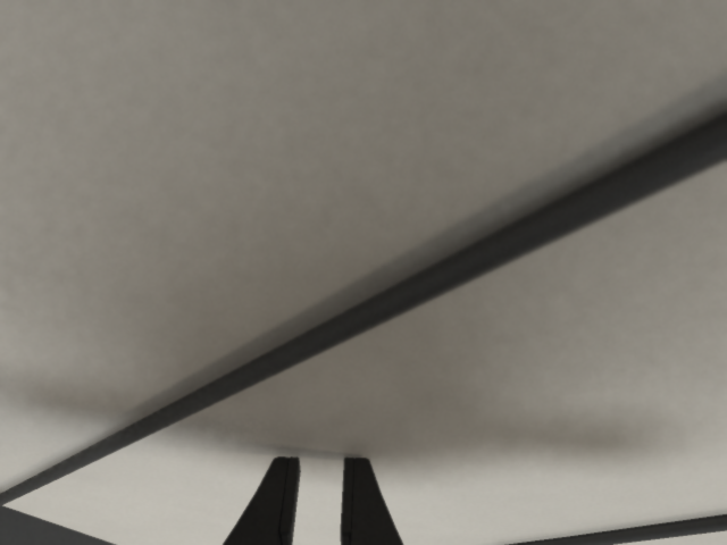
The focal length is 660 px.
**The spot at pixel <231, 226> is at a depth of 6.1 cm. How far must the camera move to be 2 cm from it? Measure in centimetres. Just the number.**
4.1

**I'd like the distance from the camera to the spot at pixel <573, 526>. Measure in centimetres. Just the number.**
15.1

